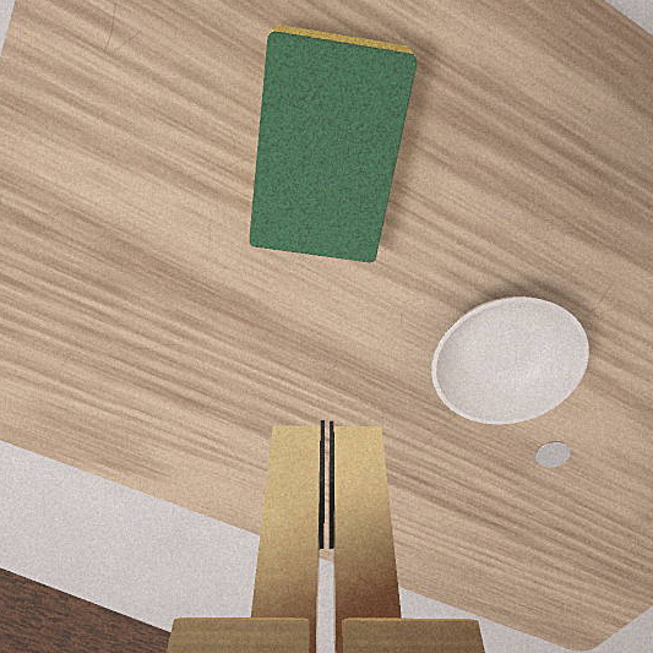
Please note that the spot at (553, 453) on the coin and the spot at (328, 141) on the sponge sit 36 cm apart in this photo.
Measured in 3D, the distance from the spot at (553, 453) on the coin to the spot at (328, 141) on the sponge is 36 cm.
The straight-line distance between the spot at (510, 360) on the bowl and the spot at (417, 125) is 21 cm.
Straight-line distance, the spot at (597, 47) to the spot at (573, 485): 39 cm.
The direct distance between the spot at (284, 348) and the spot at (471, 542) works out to 30 cm.
